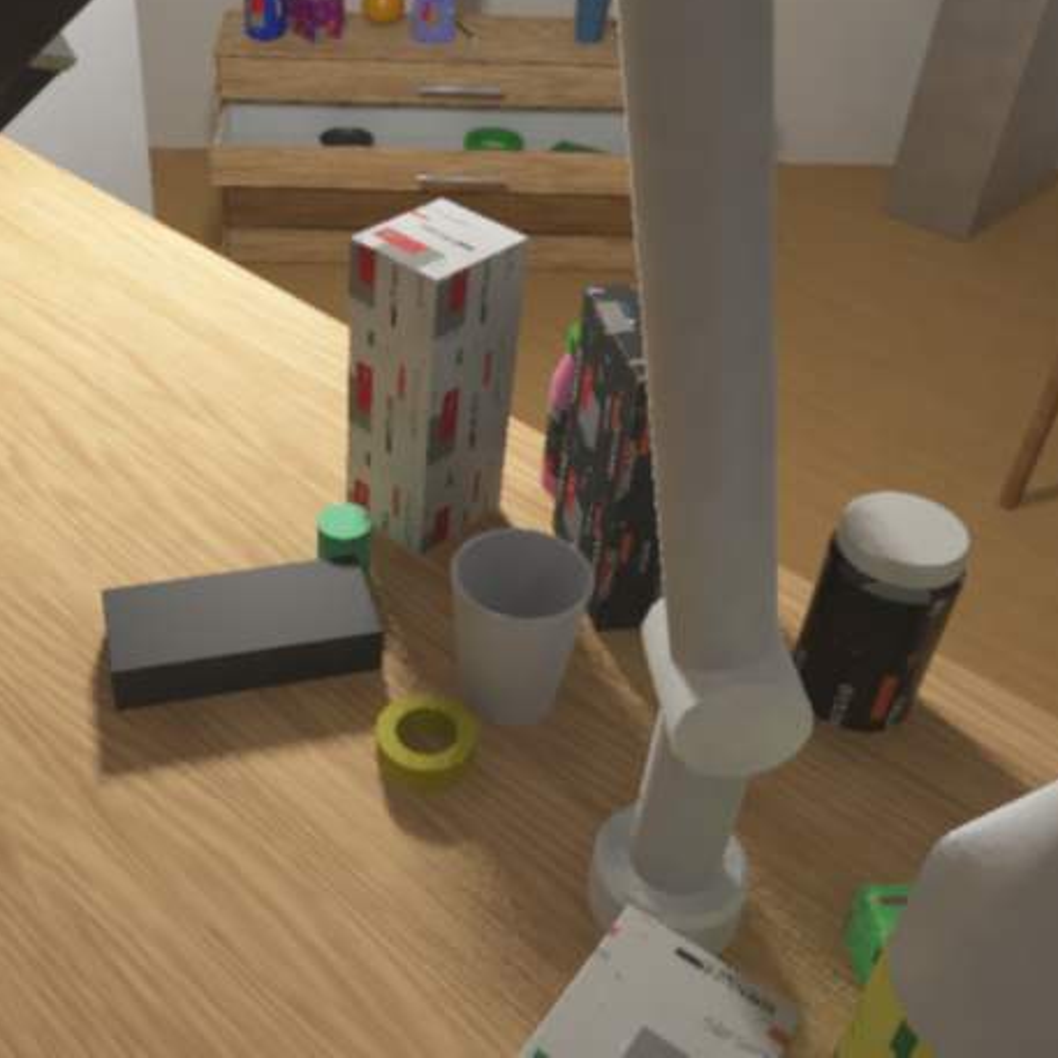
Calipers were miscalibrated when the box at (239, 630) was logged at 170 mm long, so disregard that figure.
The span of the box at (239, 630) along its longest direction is 144 mm.
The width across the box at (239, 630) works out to 69 mm.
